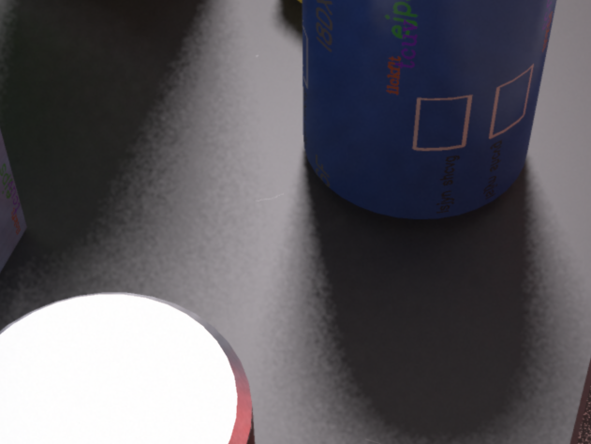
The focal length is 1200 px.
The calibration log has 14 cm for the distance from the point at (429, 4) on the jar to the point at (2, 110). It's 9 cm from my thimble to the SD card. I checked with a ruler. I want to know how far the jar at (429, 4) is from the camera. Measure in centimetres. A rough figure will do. Depth: 25 cm.
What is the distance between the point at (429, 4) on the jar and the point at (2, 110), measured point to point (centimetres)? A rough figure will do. It's 14 cm.
